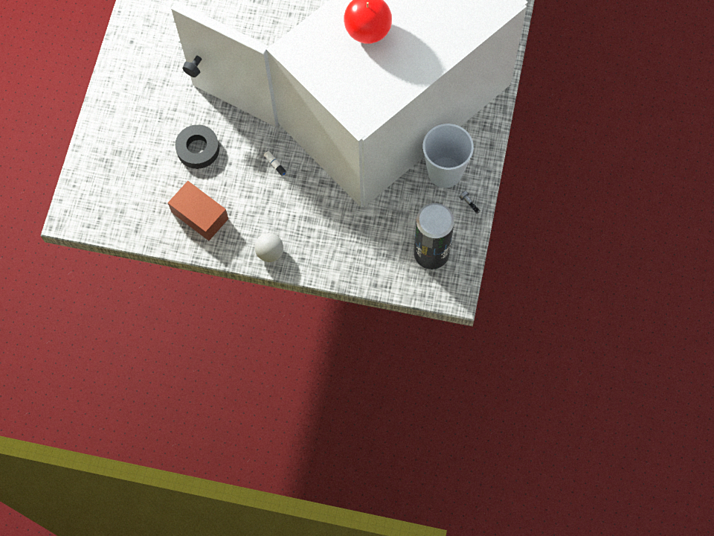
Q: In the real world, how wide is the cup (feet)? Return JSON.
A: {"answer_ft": 0.2}
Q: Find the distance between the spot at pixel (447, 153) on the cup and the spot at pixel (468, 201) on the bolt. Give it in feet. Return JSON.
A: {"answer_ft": 0.3}
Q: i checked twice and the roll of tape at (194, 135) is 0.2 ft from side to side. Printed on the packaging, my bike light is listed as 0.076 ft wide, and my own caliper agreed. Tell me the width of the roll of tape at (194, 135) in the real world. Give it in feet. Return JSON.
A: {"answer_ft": 0.2}
